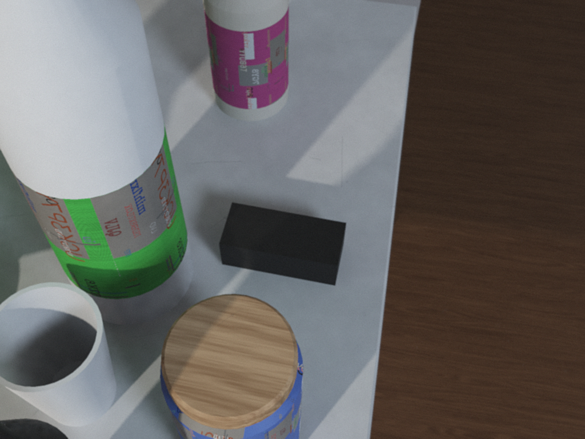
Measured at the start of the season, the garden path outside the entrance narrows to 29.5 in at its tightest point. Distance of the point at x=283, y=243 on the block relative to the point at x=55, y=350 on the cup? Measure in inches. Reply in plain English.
Measured in 3D, the distance from the point at x=55, y=350 on the cup to the point at x=283, y=243 on the block is 6.6 in.
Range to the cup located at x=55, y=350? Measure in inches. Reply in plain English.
Seen from the camera, the cup located at x=55, y=350 lies at a depth of 18.6 in.
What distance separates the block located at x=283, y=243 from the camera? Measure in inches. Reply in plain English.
The distance between the lens and the block located at x=283, y=243 is 20.2 in.
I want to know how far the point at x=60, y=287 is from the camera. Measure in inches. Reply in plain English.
In camera coordinates, the point at x=60, y=287 has a depth of 16.7 in.
